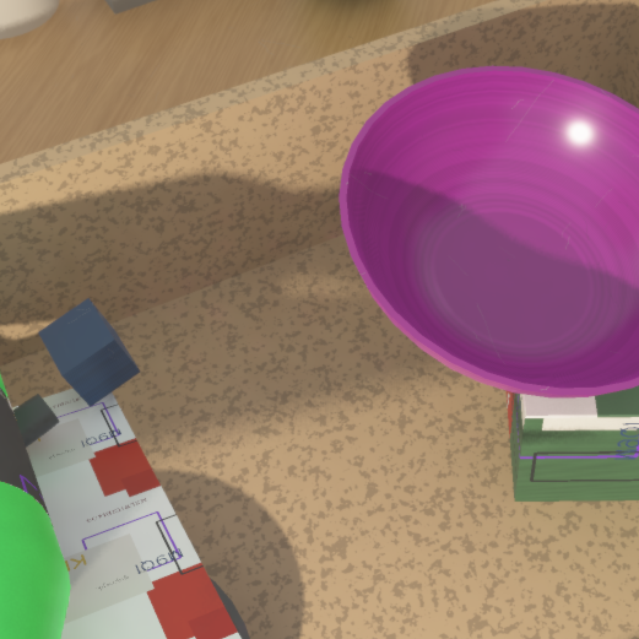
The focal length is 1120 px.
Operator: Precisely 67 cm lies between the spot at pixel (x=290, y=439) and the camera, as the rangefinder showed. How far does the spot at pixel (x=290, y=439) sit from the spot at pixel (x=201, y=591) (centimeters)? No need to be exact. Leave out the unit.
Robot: 21
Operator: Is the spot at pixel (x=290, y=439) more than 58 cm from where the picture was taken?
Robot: Yes
